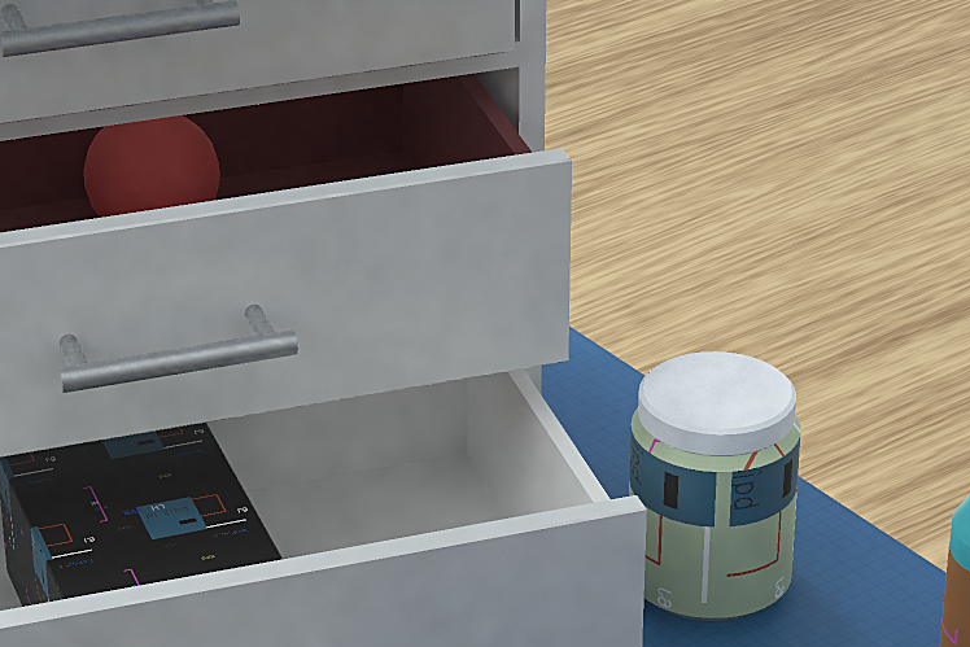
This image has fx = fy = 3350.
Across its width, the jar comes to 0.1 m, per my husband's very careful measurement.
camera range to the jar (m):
1.97
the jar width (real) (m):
0.1
